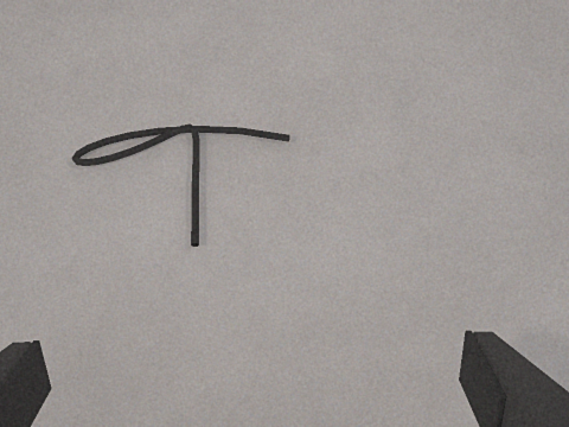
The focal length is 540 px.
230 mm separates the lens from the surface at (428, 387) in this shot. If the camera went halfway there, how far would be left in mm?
115 mm

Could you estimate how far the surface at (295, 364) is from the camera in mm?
236 mm

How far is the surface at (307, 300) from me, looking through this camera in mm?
251 mm

